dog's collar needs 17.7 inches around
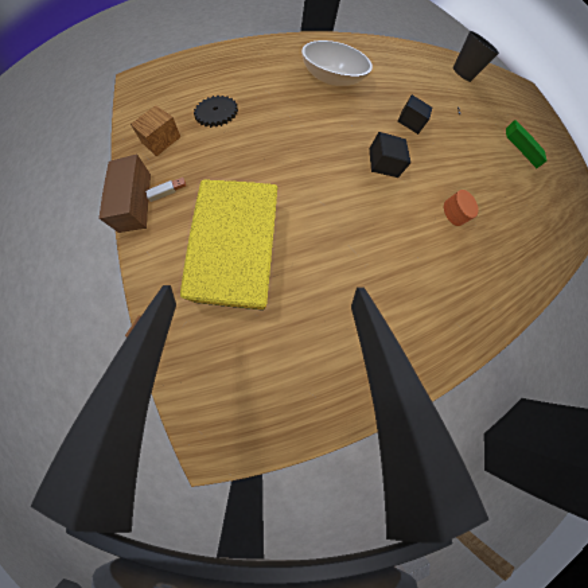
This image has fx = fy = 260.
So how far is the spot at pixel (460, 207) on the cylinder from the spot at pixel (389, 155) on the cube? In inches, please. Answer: About 3.8 inches
